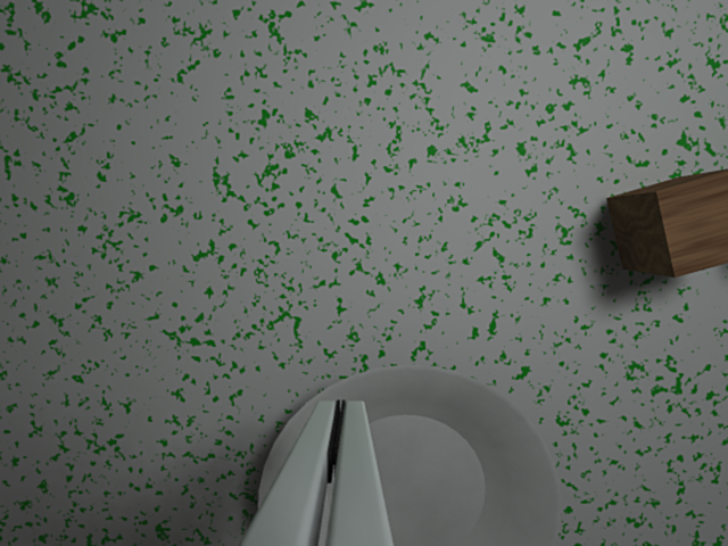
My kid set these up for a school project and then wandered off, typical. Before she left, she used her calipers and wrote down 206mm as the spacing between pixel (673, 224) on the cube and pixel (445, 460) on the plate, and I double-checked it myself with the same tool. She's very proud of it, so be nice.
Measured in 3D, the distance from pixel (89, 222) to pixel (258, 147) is 127mm.
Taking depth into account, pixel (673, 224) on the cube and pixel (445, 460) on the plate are 206mm apart.
